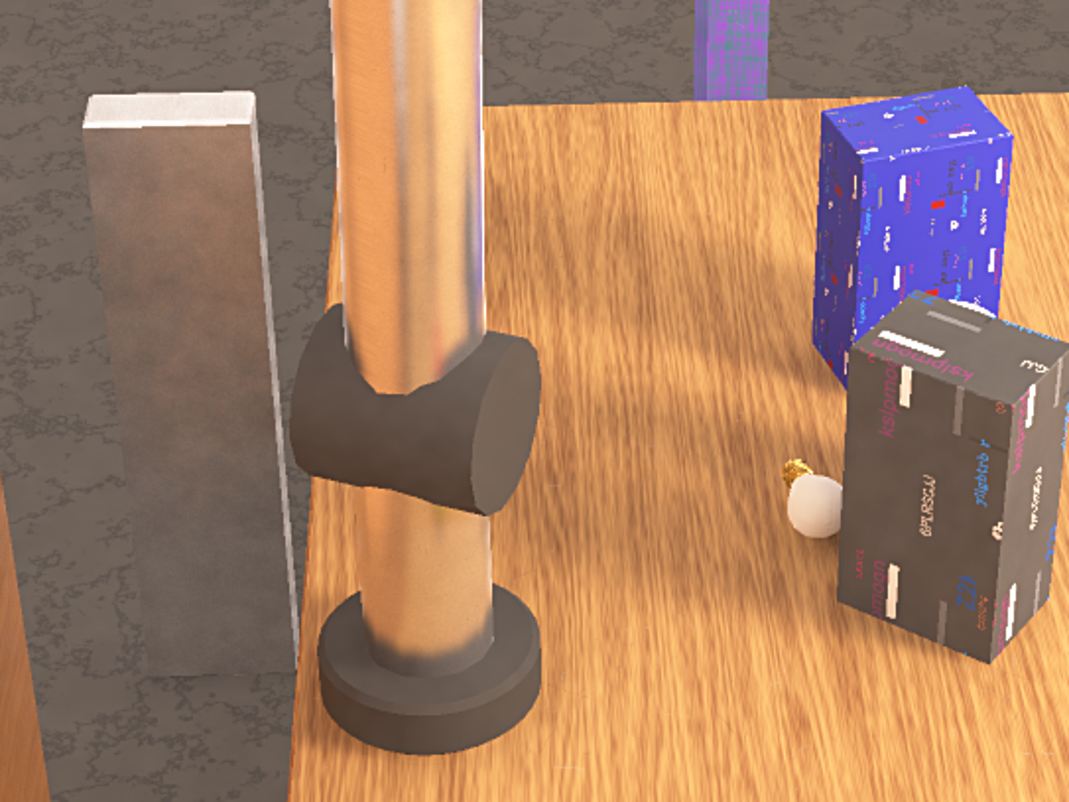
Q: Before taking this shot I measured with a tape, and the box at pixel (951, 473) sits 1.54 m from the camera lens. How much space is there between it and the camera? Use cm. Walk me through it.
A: Depth = 154.0 cm, as given
No estimate is needed, so the answer is 154.0 cm.
